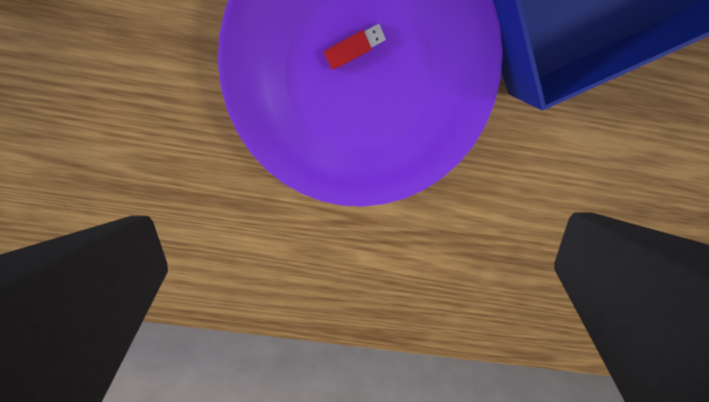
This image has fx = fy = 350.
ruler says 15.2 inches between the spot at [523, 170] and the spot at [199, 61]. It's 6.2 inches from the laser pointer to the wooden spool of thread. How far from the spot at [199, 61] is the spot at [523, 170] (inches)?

15.2 inches

